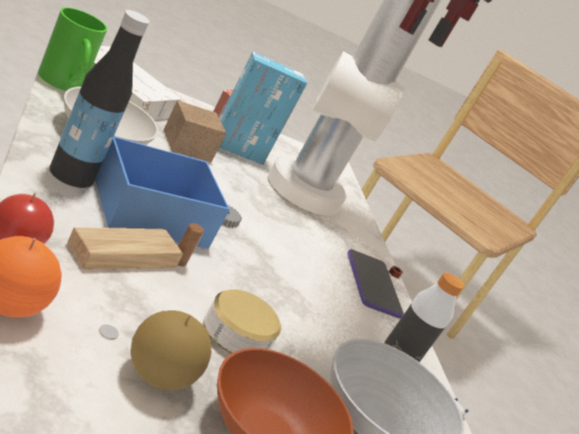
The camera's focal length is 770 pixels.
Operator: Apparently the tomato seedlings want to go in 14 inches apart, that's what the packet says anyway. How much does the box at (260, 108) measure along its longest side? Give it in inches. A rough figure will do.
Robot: About 7 inches
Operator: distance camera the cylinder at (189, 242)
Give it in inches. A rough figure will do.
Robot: About 37 inches
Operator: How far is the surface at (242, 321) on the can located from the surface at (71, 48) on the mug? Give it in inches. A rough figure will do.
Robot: About 22 inches
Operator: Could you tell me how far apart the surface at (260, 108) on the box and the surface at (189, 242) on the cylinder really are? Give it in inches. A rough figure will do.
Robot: About 16 inches
